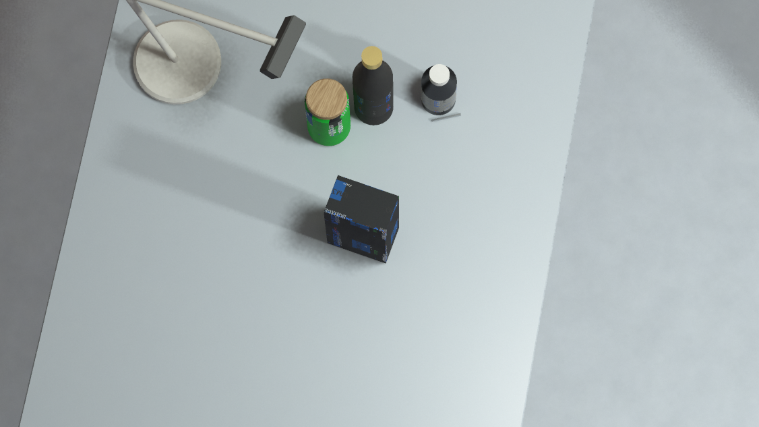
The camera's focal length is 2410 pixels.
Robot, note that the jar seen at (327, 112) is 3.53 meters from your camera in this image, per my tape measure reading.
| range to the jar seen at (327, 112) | 3.53 meters. |
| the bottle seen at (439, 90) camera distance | 3.58 meters. |
